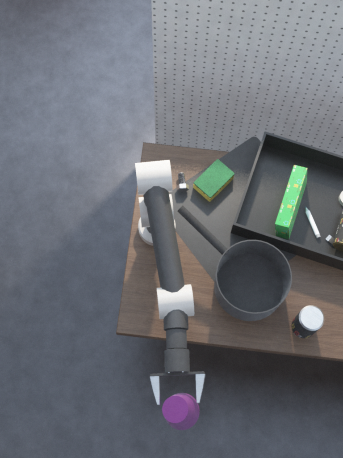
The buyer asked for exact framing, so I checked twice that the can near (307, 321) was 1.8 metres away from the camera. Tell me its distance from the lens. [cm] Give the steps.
Depth = 180.0 cm (from the question)
There's nothing to calculate: the depth is 180.0 cm.
